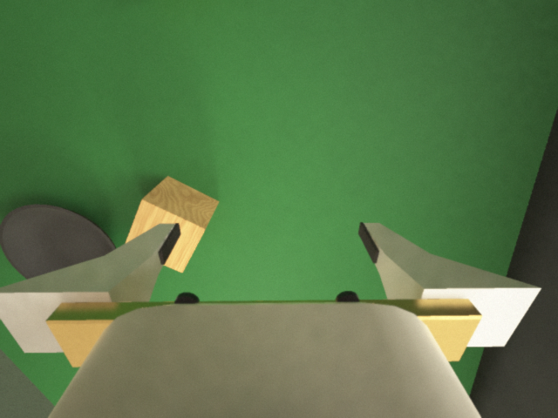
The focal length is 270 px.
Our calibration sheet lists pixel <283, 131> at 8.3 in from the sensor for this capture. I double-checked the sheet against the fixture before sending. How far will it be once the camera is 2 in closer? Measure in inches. 6.3 in
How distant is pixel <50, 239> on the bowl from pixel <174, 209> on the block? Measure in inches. 6.2 in
